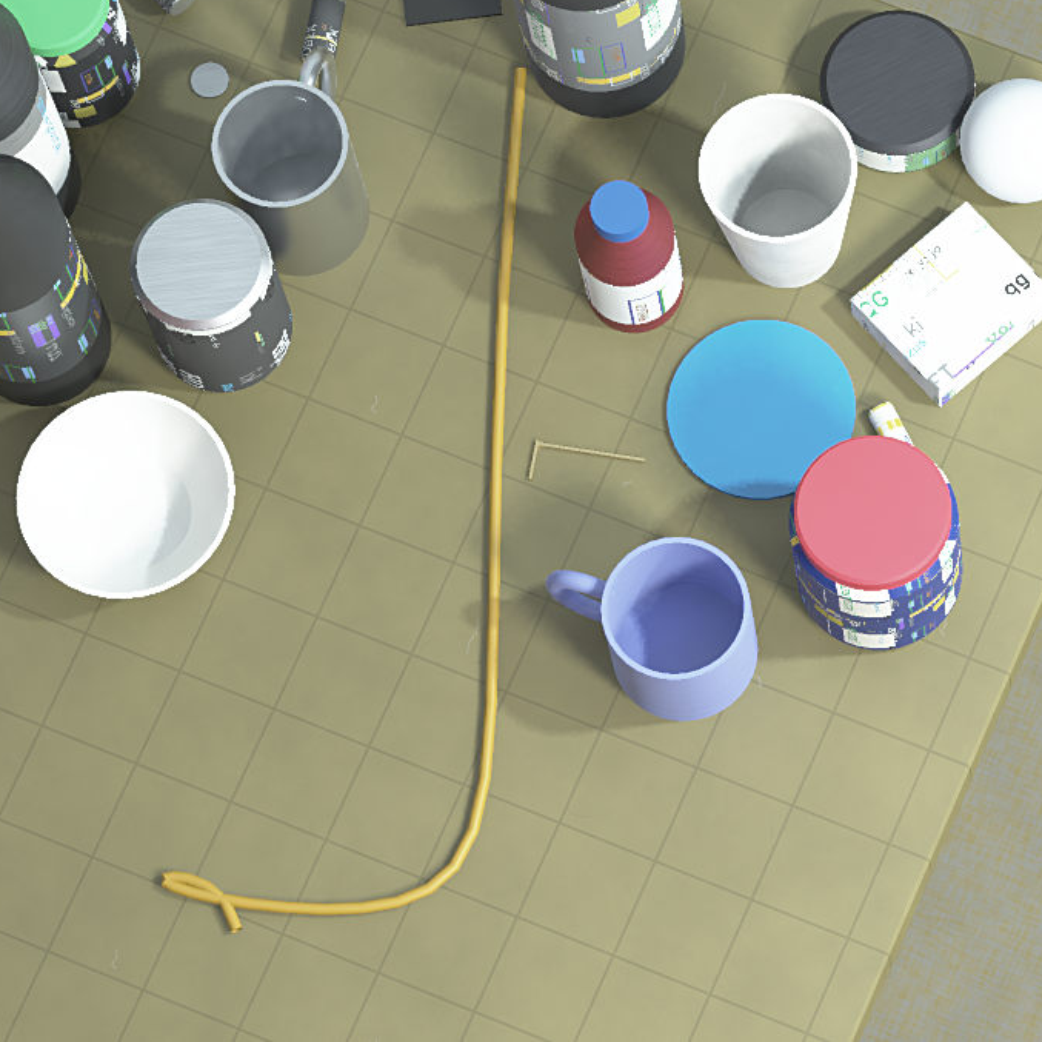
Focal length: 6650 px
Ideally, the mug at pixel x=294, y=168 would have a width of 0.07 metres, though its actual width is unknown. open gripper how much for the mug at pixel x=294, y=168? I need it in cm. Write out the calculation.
Distance ~ 361.3 cm
Endpoints: (222, 183), (352, 151)
Size in pixels = sqrt((352 - 222)**2 + (183 - 151)**2) = 134 px
Actual size = distance * size in pixels / focal length = 361.3 * 134 / 6650 = 7.3 cm
